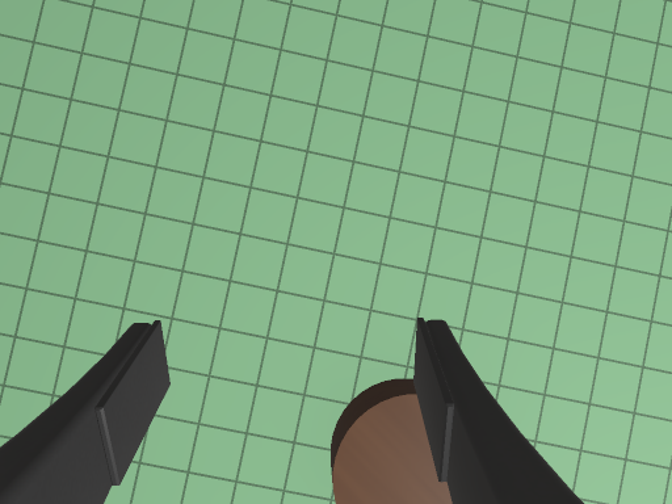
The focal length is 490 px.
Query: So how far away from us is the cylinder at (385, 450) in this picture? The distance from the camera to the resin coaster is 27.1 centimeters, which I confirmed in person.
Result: About 14.2 centimeters.
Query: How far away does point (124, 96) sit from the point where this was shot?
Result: About 16.2 centimeters.
